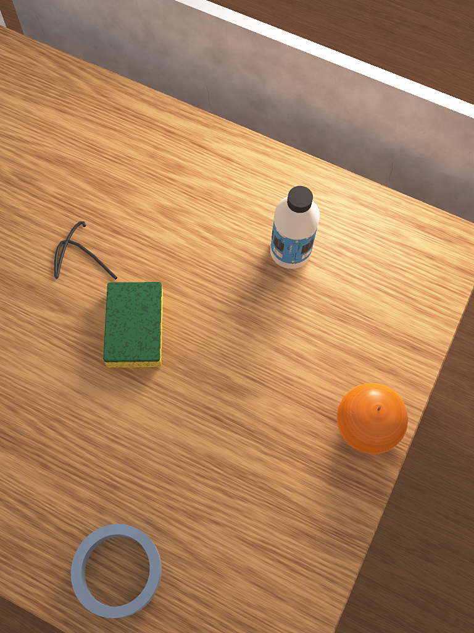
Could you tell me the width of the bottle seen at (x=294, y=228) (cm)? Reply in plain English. It measures about 5.5 cm.
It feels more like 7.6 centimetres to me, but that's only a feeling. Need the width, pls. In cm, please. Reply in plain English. Maybe 5.5 cm.
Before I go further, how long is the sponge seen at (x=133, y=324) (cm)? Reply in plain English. I make the sponge seen at (x=133, y=324) about 11.1 cm.
